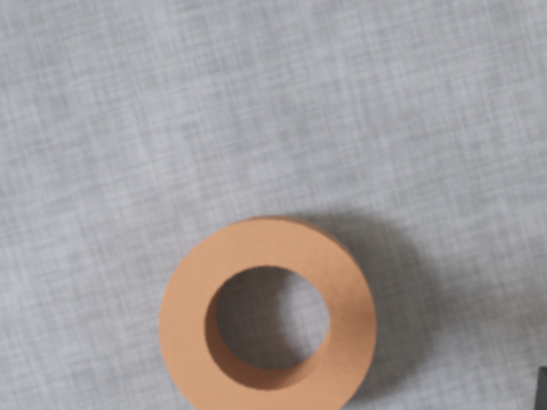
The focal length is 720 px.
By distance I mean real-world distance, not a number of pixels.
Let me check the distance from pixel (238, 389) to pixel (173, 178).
About 0.06 meters.

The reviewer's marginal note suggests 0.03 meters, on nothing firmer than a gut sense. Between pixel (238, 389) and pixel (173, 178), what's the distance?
About 0.06 meters.

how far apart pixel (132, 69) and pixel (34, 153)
About 0.035 meters.

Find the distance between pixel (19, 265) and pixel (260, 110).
About 0.08 meters.

